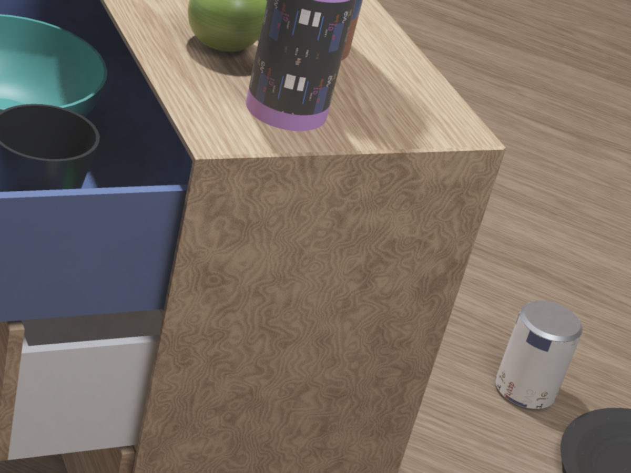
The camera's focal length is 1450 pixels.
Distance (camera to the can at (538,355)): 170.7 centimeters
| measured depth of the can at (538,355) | 170.7 centimeters |
